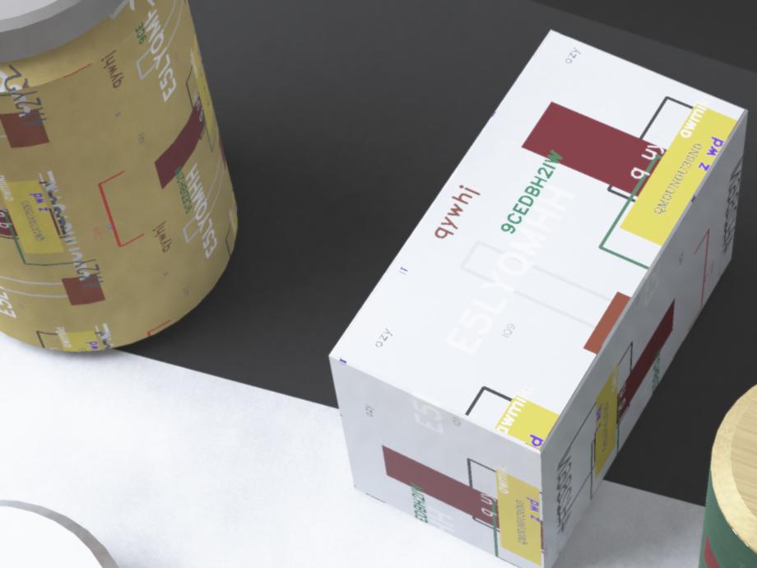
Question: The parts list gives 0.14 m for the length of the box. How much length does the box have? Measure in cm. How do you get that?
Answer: True span = 14.0 cm (as stated)
No estimate is needed, so the answer is 14.0 cm.
